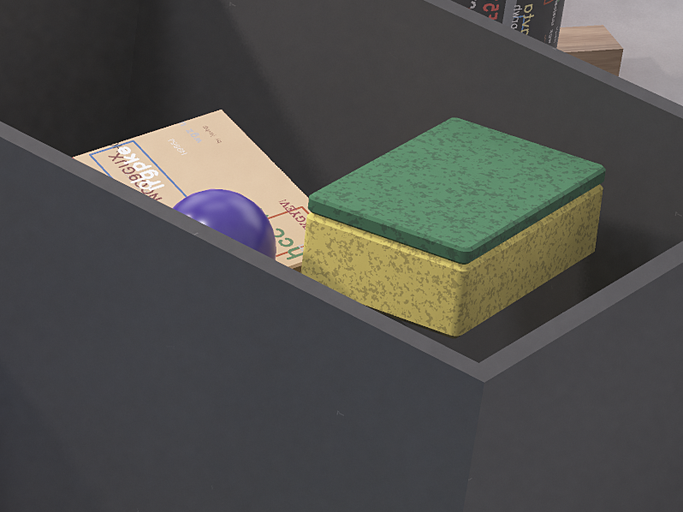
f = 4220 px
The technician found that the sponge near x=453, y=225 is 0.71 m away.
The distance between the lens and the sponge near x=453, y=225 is 0.71 m.
